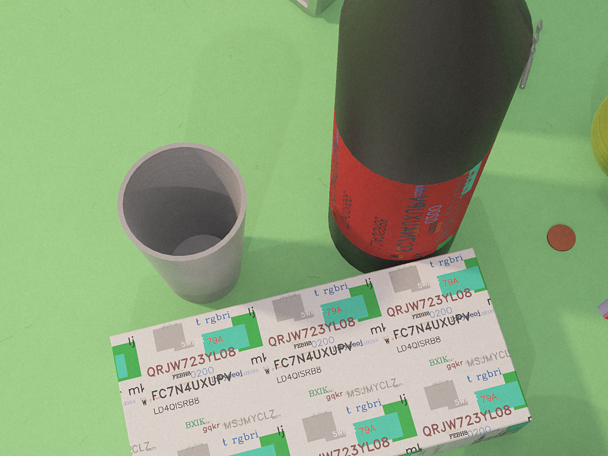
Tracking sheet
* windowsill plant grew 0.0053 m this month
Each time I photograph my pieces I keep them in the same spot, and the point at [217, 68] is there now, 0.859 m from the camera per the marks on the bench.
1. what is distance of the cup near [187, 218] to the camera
approximately 0.762 m
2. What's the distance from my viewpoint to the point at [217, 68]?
0.859 m
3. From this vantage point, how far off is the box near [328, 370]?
approximately 0.699 m
